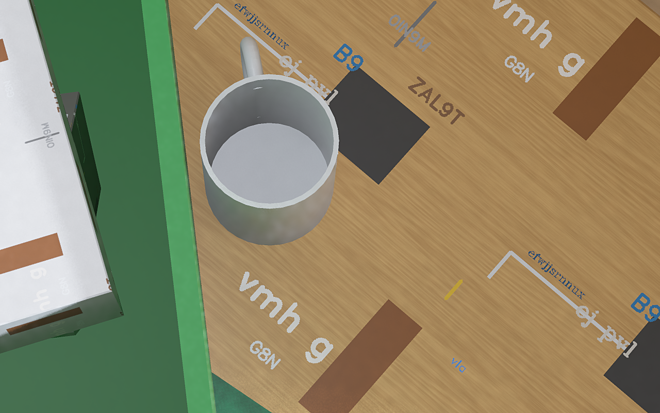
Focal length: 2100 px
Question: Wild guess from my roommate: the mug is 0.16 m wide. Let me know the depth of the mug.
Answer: approx. 1.32 m

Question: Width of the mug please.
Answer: approx. 0.08 m

